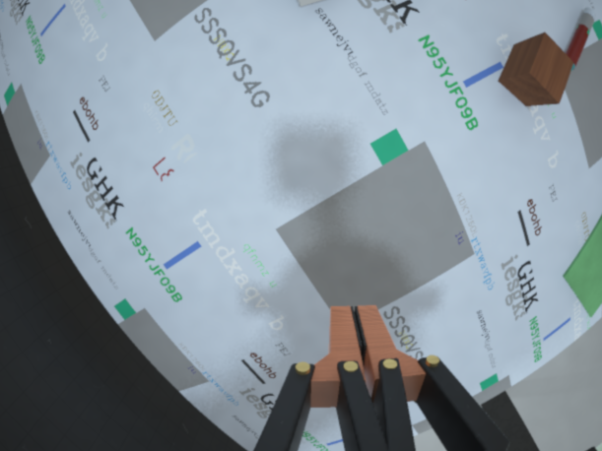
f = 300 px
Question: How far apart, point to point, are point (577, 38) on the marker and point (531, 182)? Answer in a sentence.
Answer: That's roughly 12.5 centimetres.

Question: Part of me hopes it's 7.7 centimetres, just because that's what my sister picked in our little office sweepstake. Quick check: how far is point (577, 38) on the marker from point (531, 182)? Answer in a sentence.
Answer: I'd say 12.5 centimetres.

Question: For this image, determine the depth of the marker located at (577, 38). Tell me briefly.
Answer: Roughly 12.3 centimetres.

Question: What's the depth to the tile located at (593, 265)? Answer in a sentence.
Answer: Its depth is about 17.9 centimetres.

